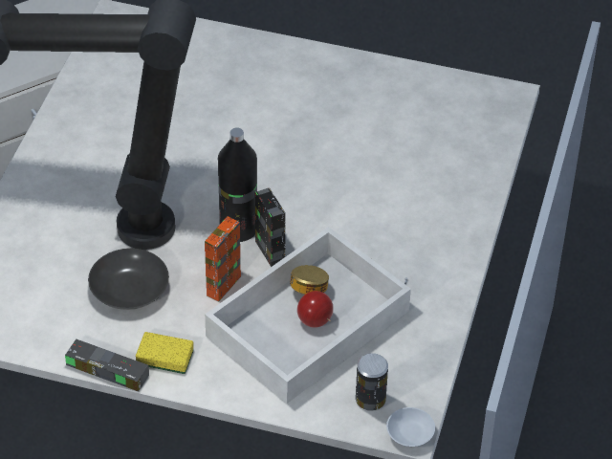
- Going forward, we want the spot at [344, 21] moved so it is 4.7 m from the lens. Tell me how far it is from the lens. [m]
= 6.17
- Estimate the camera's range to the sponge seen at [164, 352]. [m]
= 4.11
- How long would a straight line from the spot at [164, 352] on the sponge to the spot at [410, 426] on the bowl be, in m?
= 0.56
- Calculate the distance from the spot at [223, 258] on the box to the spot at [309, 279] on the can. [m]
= 0.2
